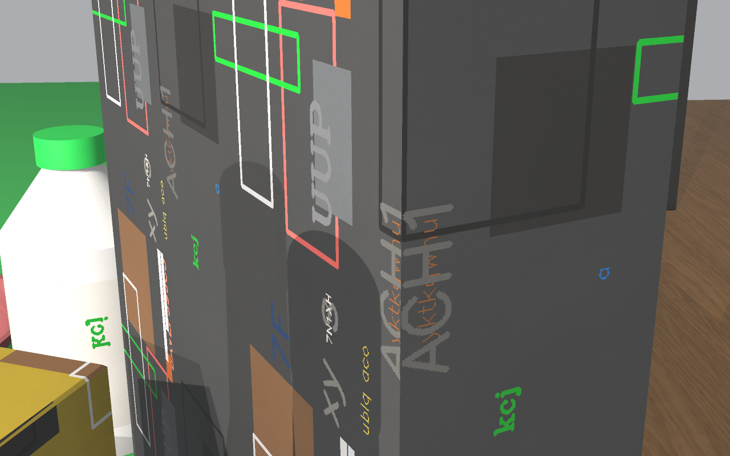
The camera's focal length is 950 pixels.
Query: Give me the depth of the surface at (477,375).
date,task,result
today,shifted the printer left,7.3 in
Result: ~6.2 in
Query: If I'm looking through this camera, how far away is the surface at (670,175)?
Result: ~119.2 in
